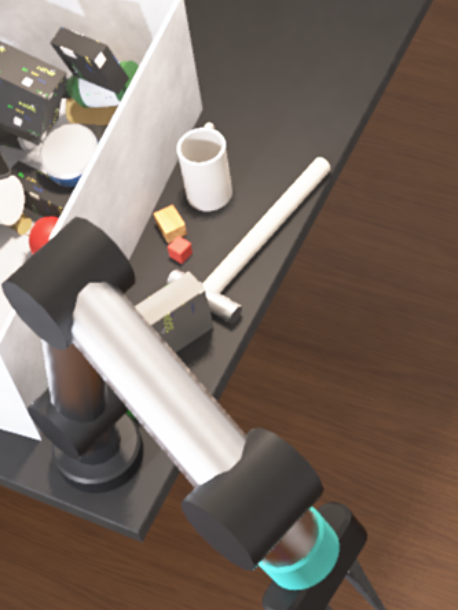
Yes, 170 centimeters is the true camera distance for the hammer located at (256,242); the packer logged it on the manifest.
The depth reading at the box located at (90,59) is 166.7 centimeters.
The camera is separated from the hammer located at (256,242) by 170 centimeters.
